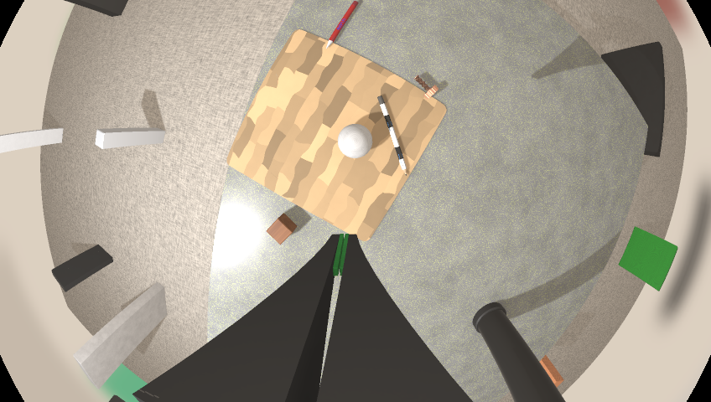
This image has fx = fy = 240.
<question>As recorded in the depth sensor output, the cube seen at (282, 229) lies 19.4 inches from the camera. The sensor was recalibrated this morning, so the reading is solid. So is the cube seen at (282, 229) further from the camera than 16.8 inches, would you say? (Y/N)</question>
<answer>Y.</answer>
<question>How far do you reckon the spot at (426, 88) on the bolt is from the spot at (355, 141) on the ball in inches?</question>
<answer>I get 7.5 inches.</answer>
